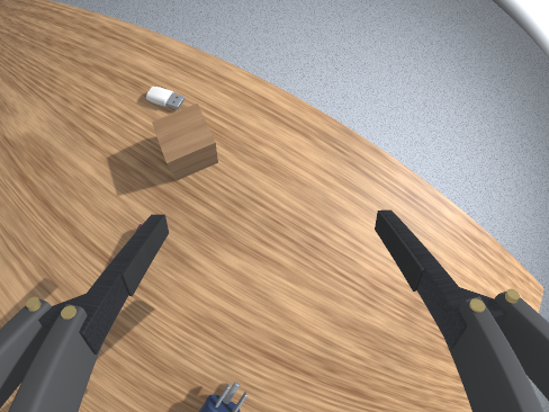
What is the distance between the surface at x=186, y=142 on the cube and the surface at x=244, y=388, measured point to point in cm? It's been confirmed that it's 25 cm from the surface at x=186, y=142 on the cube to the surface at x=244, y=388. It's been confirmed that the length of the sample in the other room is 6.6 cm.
25 cm

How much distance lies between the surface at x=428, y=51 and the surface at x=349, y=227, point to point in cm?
248.4 cm

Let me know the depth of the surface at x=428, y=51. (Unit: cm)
187.5 cm

